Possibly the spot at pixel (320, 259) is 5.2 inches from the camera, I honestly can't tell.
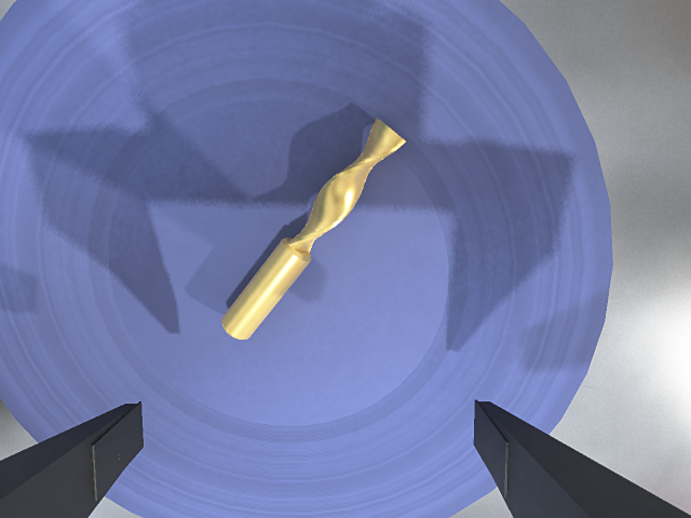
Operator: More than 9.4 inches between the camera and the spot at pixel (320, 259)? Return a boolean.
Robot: false
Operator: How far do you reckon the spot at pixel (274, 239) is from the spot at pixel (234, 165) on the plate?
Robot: 1.2 inches
